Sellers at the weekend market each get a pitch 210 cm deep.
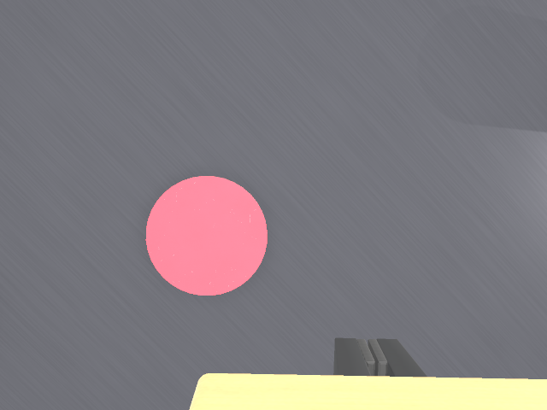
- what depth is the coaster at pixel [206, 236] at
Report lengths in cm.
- Roughly 45.7 cm.
